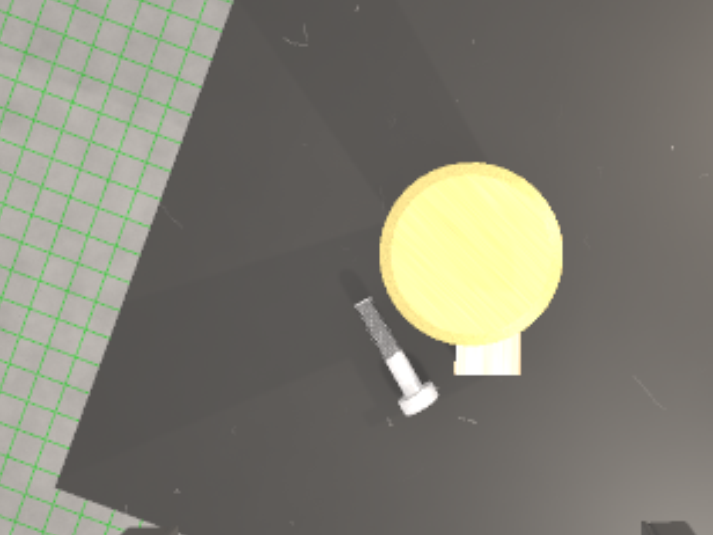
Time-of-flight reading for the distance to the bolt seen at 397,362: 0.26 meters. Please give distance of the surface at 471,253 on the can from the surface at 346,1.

It comes to 0.177 meters.

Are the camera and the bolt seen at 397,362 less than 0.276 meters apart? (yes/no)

Yes

